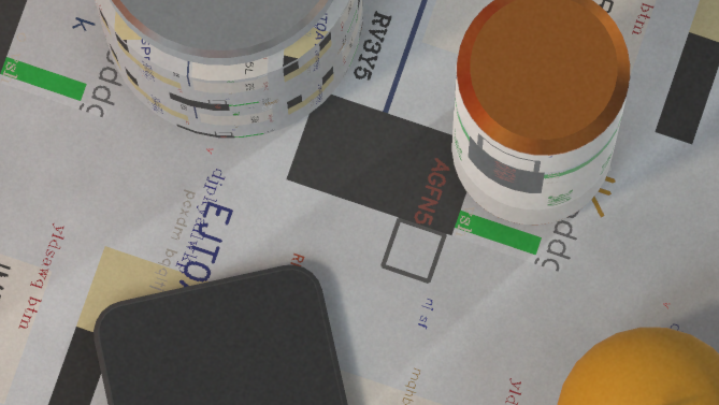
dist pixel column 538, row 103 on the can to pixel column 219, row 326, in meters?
I'd say 0.17 meters.

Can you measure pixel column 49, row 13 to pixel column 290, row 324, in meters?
The distance is about 0.13 meters.

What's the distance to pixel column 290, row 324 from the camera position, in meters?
1.56 meters from the camera.

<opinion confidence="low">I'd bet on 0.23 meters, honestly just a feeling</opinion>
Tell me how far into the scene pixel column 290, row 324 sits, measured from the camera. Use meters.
1.56 meters from the camera.

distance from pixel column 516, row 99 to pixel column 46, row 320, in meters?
Around 0.21 meters.

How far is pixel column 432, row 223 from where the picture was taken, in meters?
It's about 1.57 meters away.

